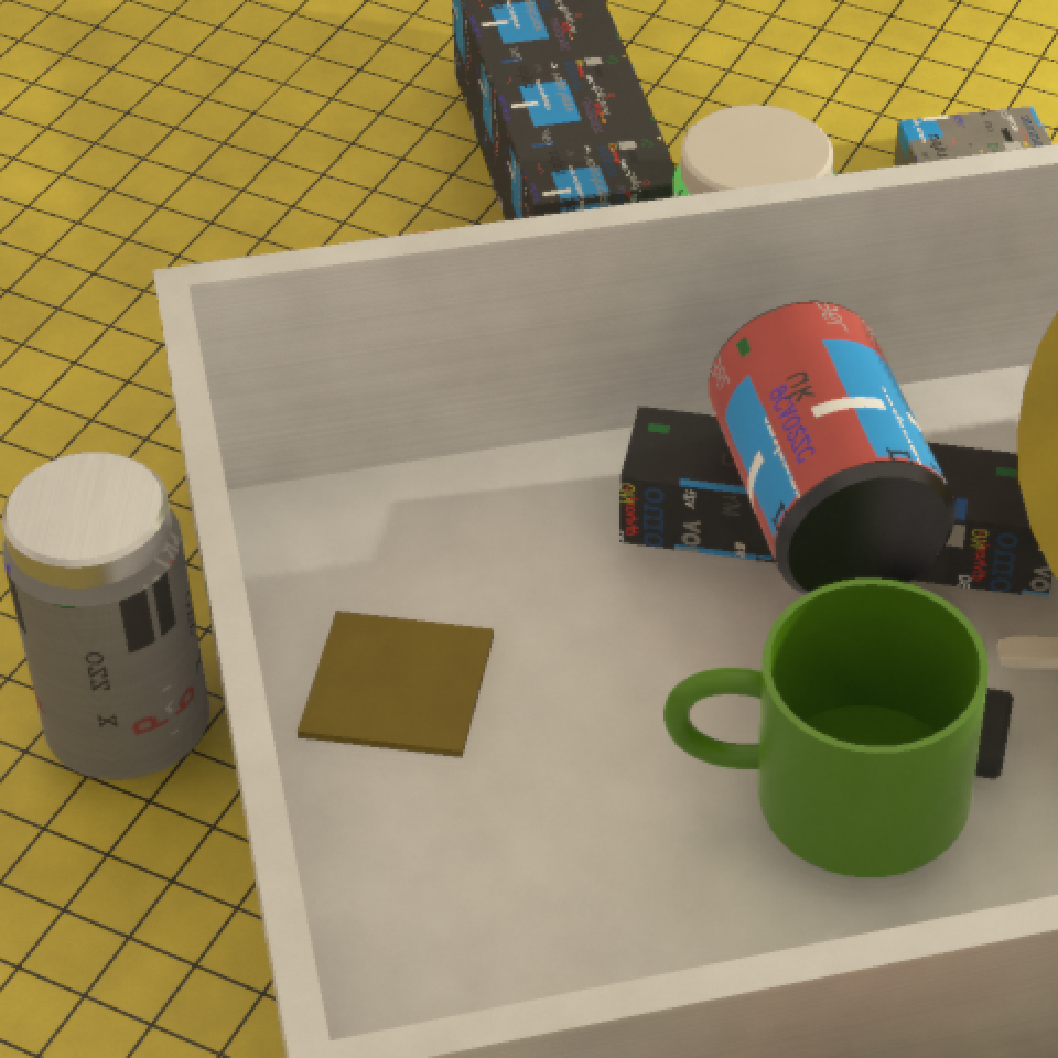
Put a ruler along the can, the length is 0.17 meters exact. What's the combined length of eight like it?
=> That comes to 1.36 meters.
